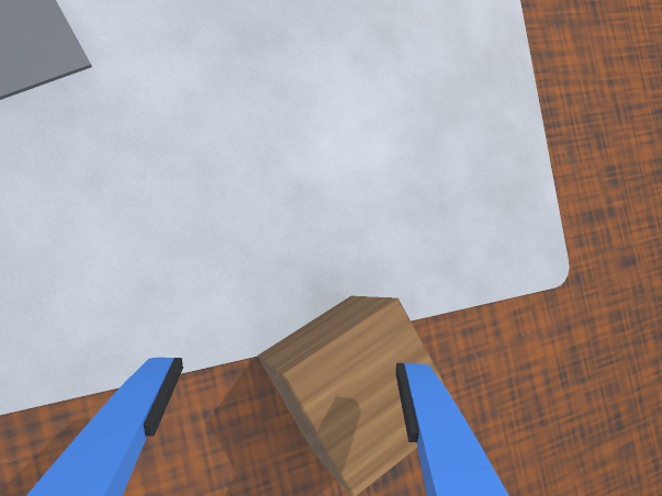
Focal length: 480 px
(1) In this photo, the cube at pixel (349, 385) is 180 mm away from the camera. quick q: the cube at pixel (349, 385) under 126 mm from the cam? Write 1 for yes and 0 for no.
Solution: 0
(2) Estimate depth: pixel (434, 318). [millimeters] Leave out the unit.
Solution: 257
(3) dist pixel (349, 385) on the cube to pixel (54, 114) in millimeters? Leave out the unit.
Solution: 166
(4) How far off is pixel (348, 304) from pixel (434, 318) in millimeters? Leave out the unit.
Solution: 58
